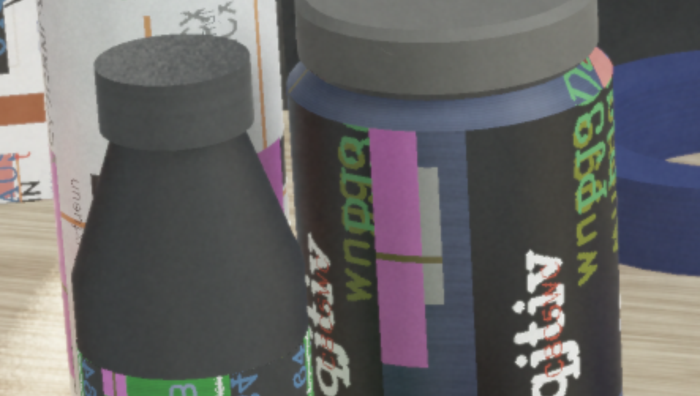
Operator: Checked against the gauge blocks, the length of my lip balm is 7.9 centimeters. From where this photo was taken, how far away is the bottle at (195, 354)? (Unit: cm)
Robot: 77.1
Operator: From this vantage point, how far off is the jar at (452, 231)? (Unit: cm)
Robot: 82.1
